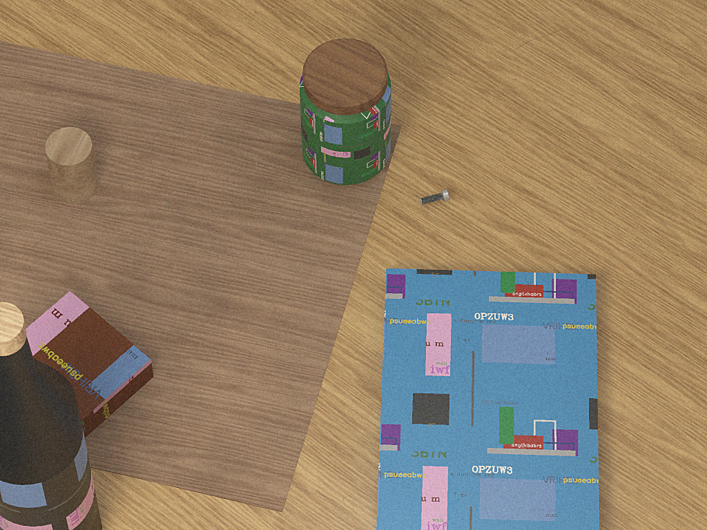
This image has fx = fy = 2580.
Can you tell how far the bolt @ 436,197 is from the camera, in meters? 2.04 meters
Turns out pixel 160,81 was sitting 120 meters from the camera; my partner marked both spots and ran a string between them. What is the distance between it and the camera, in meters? Roughly 2.11 meters. The 120 meters figure must have the wrong number or unit.
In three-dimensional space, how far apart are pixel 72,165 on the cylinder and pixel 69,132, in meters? 0.03 meters
